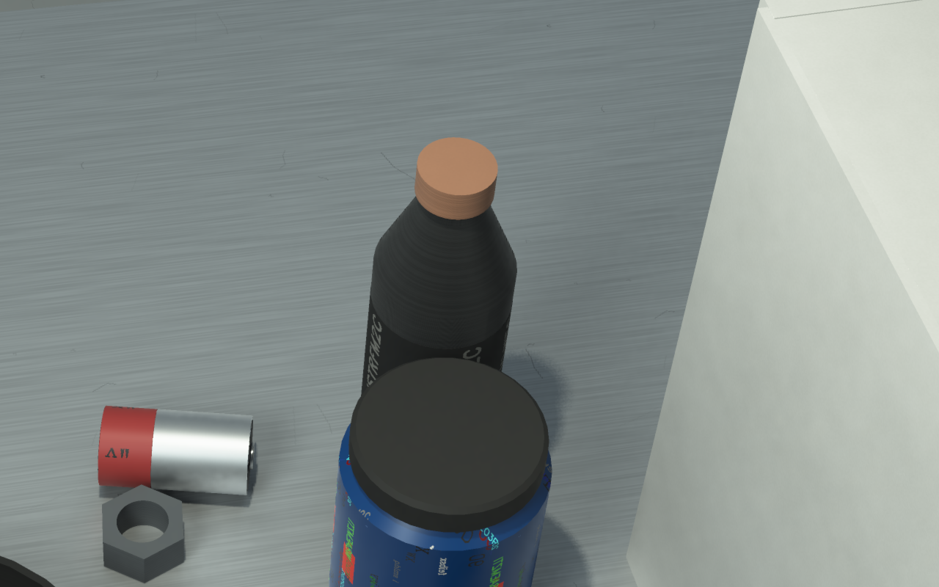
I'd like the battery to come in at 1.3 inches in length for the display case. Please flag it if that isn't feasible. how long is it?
Maybe 2.5 inches.
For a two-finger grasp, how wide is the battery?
Maybe 1.3 inches.
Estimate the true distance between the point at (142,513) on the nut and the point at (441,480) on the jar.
They're about 6.3 inches apart.
